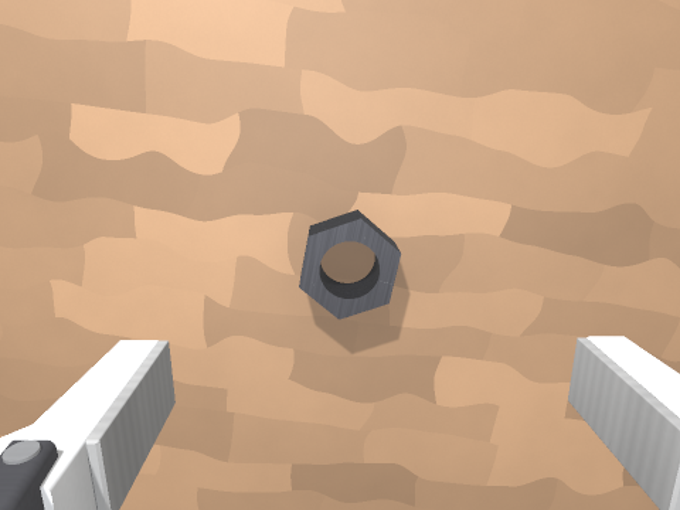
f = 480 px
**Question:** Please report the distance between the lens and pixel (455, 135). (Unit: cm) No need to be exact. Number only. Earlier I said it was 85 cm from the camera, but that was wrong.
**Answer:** 21

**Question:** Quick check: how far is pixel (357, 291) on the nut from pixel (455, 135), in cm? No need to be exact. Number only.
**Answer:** 8

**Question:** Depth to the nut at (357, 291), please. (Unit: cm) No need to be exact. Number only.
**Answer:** 21

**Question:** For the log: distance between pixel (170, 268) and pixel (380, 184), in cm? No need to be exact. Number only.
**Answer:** 10

